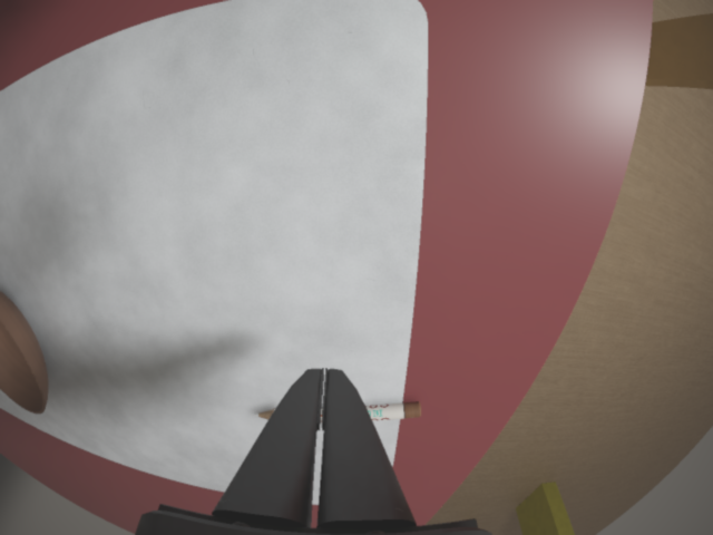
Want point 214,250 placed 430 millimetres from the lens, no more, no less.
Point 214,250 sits 167 millimetres from the camera.
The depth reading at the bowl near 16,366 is 216 millimetres.
